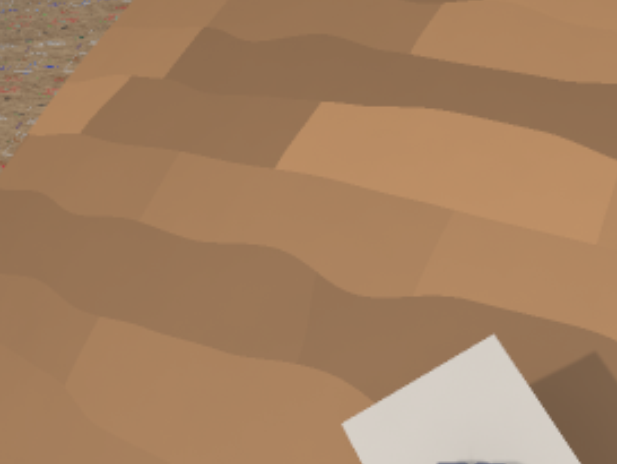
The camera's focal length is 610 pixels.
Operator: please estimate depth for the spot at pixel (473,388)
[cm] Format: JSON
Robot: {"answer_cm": 16.4}
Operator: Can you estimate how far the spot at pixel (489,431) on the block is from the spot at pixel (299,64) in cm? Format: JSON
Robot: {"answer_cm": 26.9}
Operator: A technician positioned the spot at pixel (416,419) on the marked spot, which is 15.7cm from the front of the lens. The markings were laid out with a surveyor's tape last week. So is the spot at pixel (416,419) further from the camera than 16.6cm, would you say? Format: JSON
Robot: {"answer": false}
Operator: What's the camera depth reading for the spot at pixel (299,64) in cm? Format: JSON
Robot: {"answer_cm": 35}
